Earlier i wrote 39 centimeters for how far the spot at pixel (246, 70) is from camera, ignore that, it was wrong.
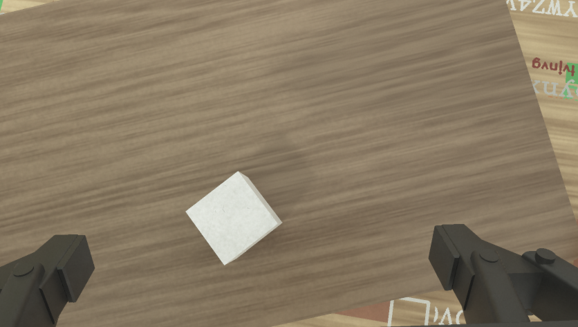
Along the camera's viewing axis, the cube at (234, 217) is 19 centimeters out.
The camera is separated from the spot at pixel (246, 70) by 24 centimeters.
